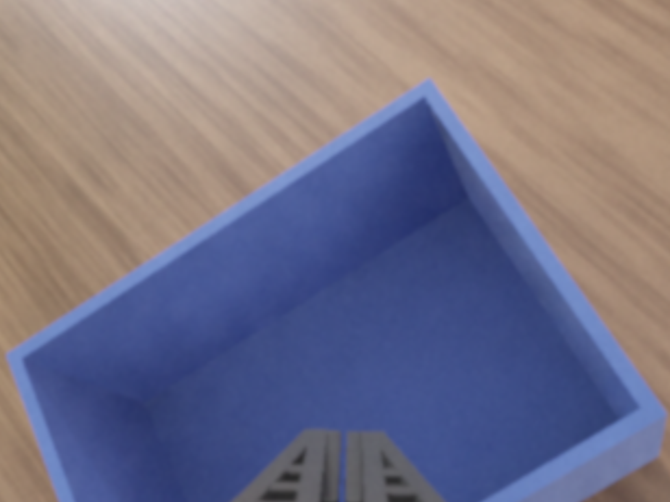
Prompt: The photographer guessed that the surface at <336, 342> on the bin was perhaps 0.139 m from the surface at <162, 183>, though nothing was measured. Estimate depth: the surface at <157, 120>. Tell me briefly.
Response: Close to 0.272 m.

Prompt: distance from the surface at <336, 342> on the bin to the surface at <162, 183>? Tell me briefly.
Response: Straight line: 0.077 m.

